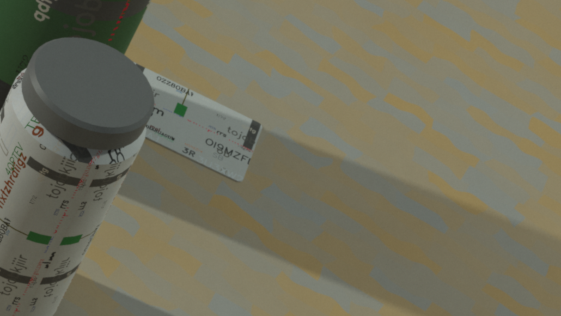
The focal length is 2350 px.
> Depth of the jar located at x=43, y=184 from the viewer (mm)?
About 1080mm from the camera.
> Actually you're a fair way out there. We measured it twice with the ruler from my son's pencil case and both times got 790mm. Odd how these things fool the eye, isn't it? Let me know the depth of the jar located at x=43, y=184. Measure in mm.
Depth: 790mm.
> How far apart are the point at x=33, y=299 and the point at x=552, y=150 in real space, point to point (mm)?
It comes to 307mm.
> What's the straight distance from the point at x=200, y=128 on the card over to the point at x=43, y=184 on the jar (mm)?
181mm
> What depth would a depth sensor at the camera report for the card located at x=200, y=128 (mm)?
Depth: 964mm.
